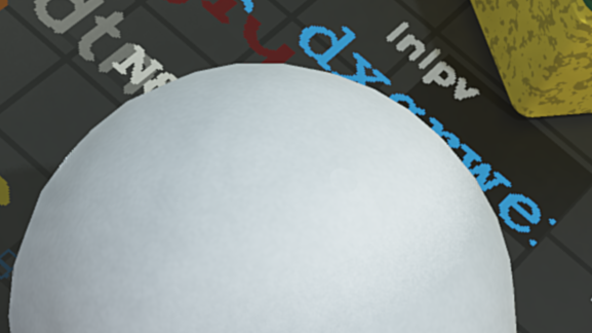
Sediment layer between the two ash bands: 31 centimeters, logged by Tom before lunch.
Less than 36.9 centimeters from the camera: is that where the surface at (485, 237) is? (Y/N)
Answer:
Y
